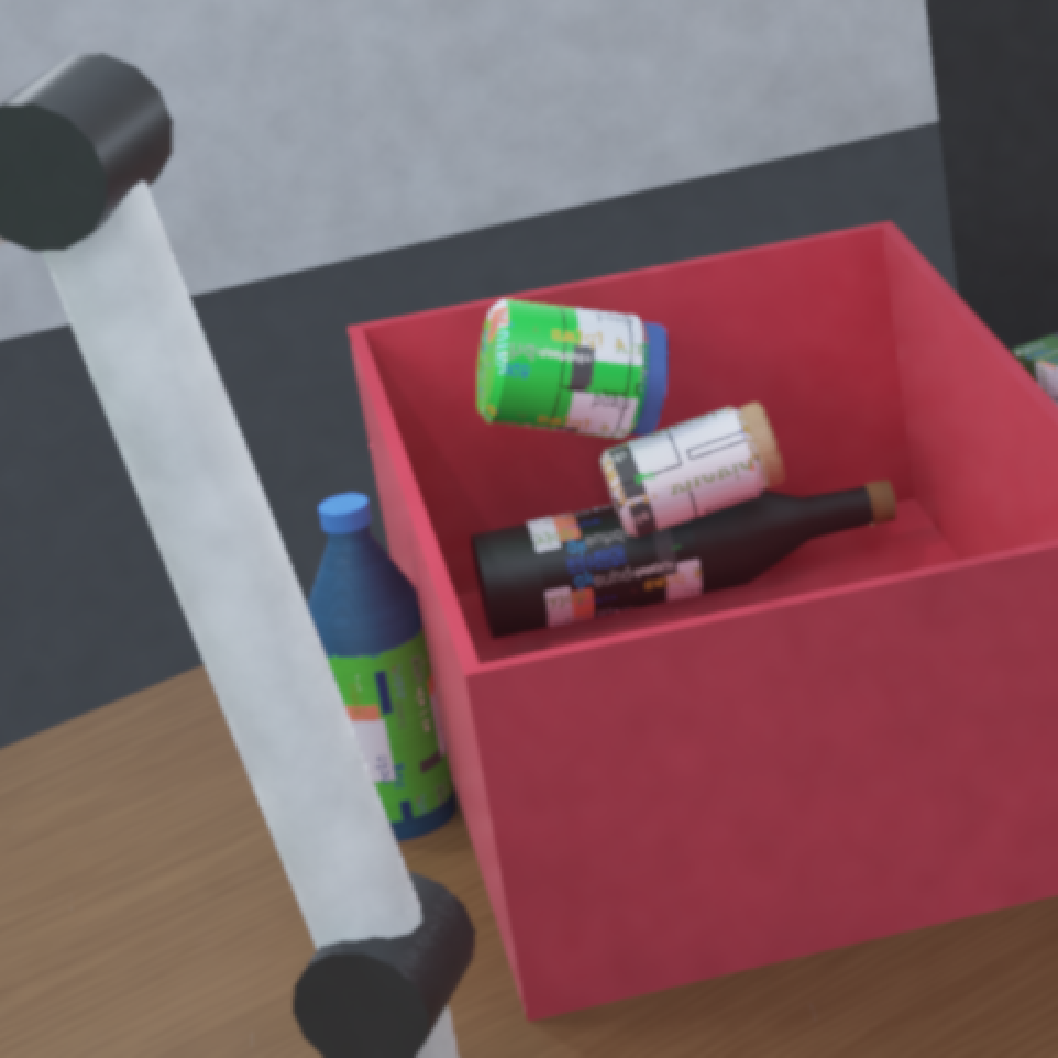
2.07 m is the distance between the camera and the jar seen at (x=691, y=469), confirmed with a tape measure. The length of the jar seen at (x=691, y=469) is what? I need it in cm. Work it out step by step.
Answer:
Depth = 207.0 cm (your figure)
Endpoints: (612, 496), (776, 440)
Size in pixels = √((776 − 612)² + (496 − 440)²) = 173 px
Focal length ≈ 3270 px
Actual size = depth × size in pixels ÷ focal length = 207.0 × 173 ÷ 3270 = 11.0 cm
